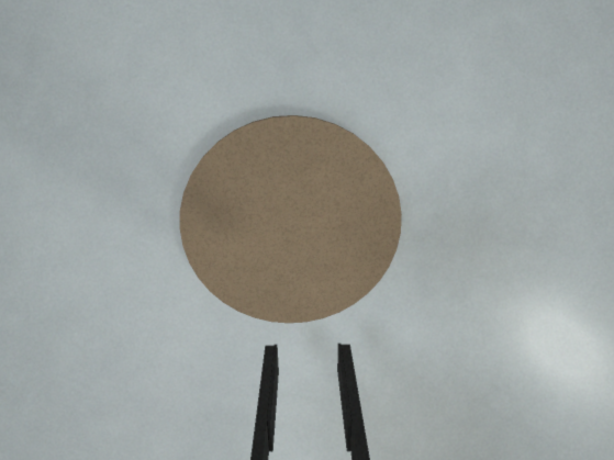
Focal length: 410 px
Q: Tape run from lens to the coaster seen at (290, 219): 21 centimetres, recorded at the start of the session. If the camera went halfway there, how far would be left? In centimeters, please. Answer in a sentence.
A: Going by the figure you gave, it's 10.5 centimetres.
